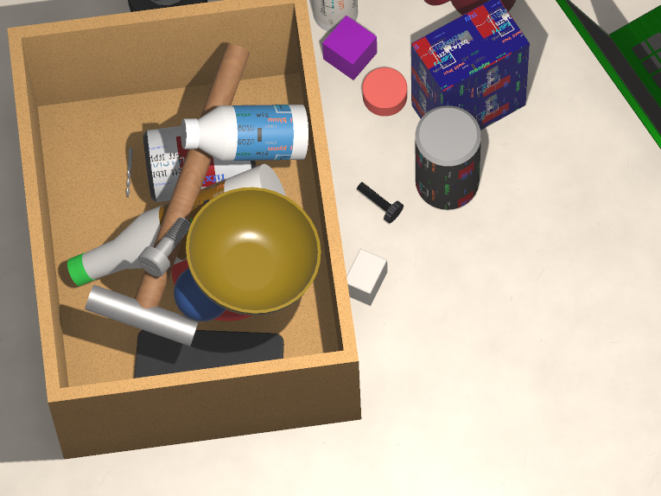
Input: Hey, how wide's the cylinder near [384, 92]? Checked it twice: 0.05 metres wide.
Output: 0.05 metres
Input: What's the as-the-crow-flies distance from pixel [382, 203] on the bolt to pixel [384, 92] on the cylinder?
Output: 0.13 metres
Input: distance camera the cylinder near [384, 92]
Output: 4.13 metres
